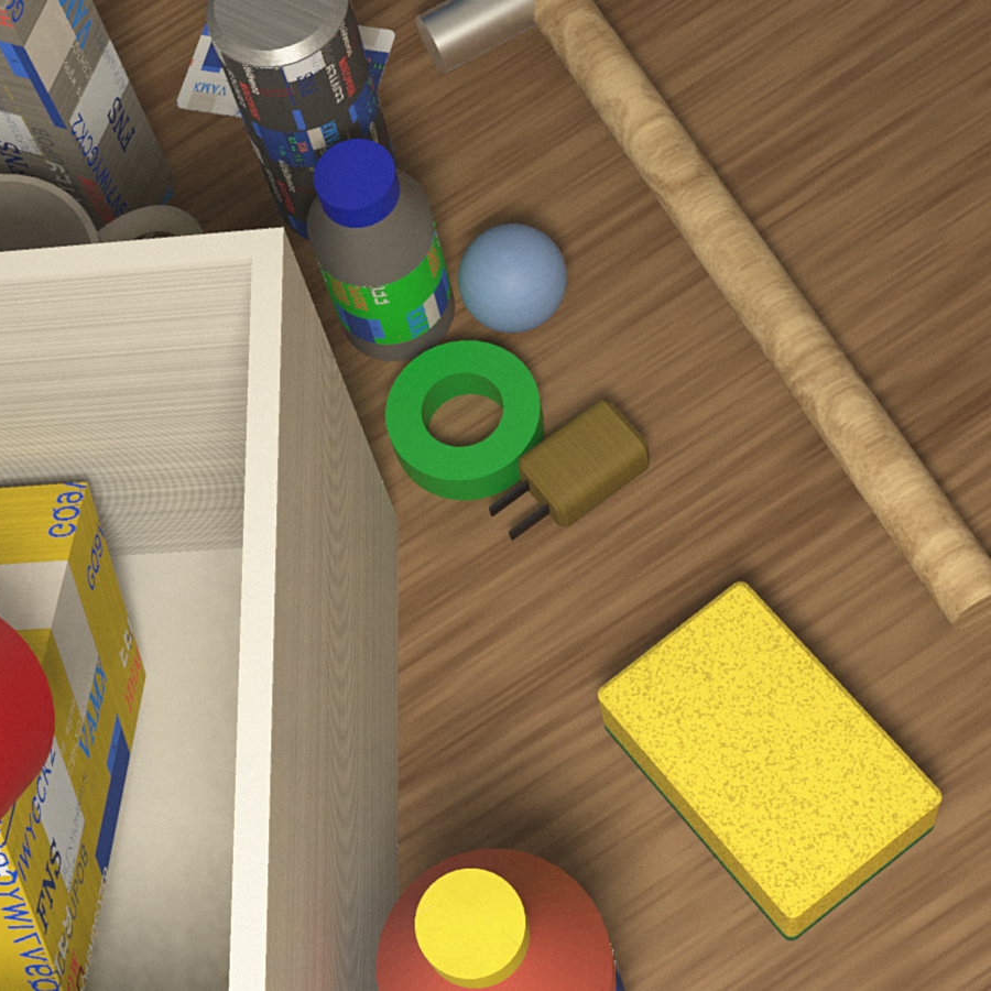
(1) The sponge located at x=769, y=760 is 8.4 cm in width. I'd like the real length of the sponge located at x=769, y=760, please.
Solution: 12.4 cm.
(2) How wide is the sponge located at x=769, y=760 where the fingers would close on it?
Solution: Based on your figure, 8.4 cm.
